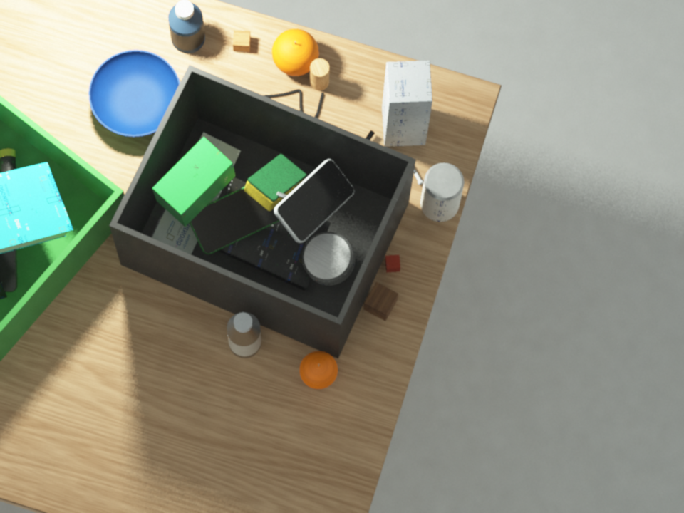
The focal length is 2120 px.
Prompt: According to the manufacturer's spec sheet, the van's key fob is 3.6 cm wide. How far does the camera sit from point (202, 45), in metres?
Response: 3.68 metres

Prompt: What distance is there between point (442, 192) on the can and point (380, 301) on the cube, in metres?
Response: 0.21 metres

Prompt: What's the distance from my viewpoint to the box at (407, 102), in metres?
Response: 3.44 metres

